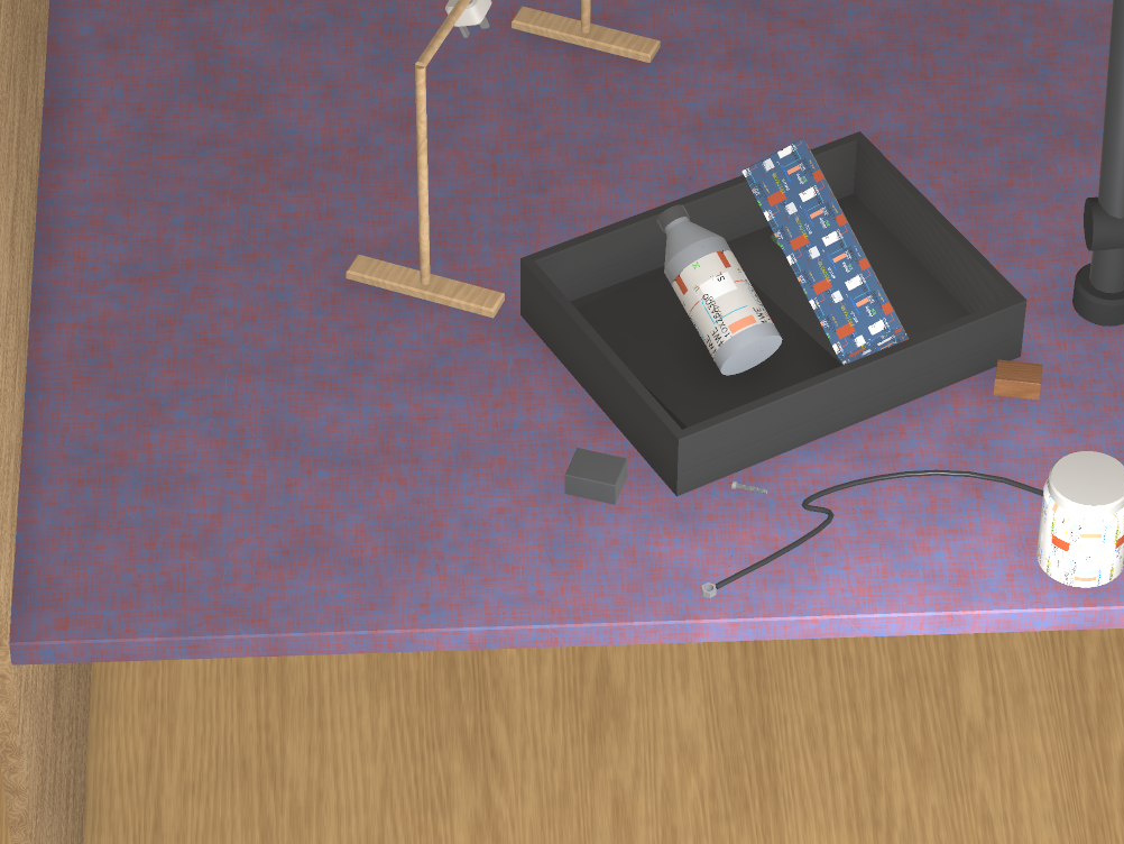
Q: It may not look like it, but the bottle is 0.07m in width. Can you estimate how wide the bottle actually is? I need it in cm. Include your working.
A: Physical span ≈ 7.0 cm (your figure)
So the width is 7.0 cm.
